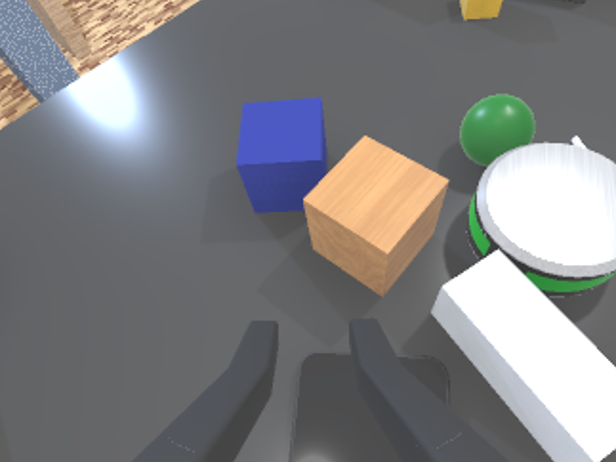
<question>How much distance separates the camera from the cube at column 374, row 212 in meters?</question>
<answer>Estimated at 0.208 m.</answer>
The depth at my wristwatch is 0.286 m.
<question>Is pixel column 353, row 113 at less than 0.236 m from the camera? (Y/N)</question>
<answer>N</answer>
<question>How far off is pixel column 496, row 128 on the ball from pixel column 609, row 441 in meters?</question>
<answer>approx 0.166 m</answer>
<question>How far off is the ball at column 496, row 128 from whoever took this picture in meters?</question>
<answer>It's roughly 0.247 m from the lens.</answer>
